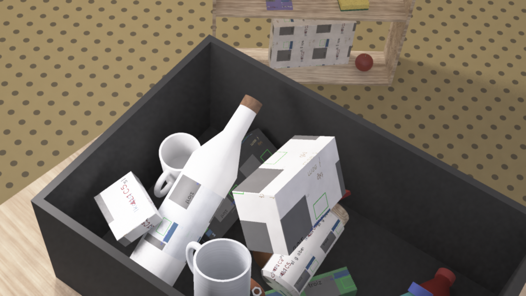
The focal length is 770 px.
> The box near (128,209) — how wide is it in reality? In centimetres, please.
7 centimetres
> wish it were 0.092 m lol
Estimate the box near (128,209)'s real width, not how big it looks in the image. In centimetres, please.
7 centimetres
